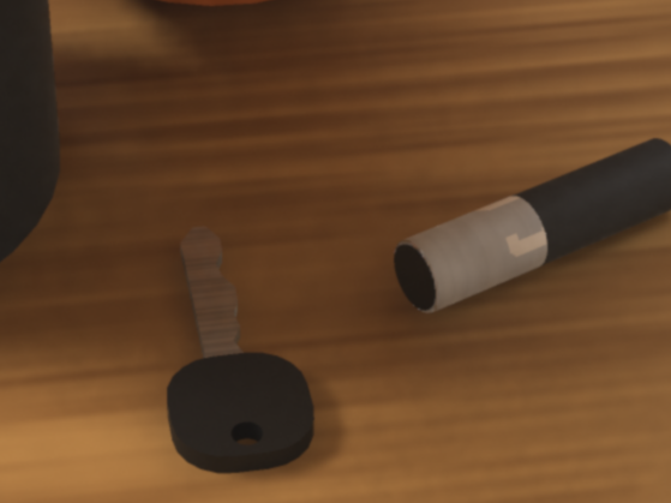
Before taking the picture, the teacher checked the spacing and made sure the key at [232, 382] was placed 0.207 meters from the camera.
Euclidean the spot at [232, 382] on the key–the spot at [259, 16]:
0.073 meters.
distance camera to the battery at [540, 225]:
0.22 meters.
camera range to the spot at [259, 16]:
0.264 meters.
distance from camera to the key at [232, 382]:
0.207 meters.
